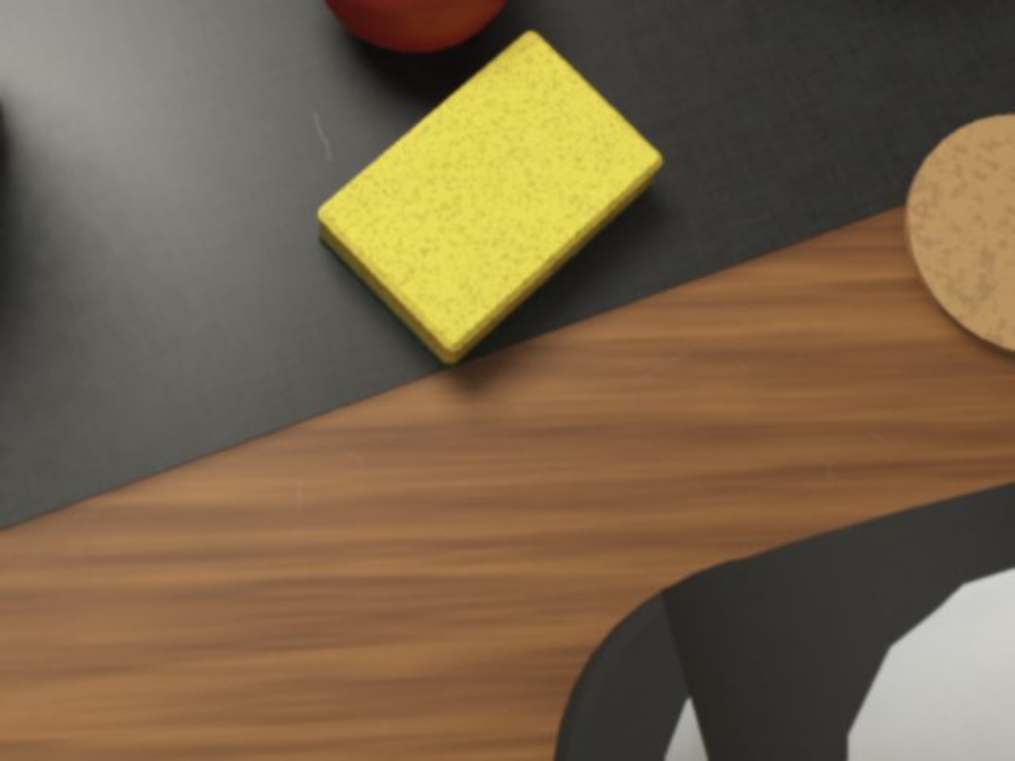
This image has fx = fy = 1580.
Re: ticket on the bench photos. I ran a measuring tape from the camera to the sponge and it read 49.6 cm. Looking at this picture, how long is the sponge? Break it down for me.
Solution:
Depth = 49.6 cm, as given
Edge pixels: (374, 299), (596, 96)
Apparent size = sqrt((596 - 374)^2 + (299 - 96)^2) = 301 px
True size = depth * apparent size / focal length = 49.6 * 301 / 1580 = 9.4 cm
